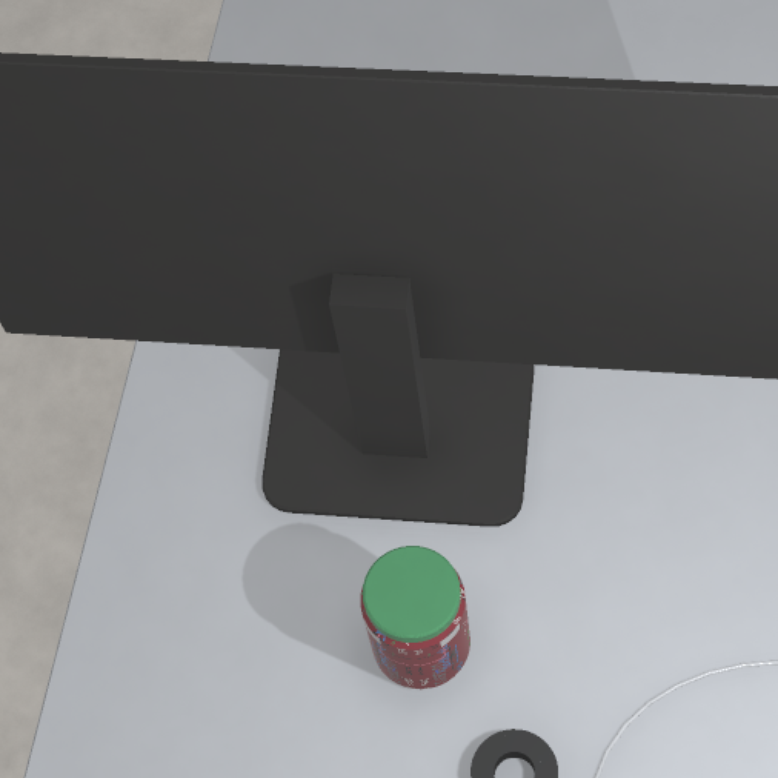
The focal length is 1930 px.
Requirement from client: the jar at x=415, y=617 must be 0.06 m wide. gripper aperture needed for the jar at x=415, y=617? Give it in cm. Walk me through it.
Depth ≈ 143.8 cm
Opposite edges: (367, 625), (465, 609)
Apparent size = √((465 − 367)² + (625 − 609)²) = 99 px
Real size = depth × apparent size ÷ focal length = 143.8 × 99 ÷ 1930 = 7.4 cm
